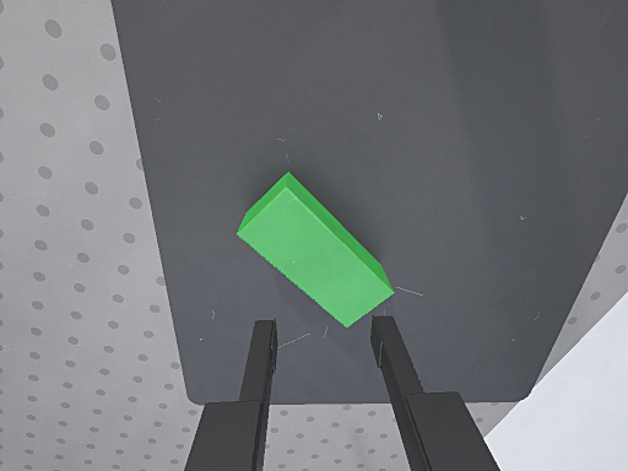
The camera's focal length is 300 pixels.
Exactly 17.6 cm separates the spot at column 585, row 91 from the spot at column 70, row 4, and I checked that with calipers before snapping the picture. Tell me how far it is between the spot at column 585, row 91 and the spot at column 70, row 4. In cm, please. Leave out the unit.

17.6

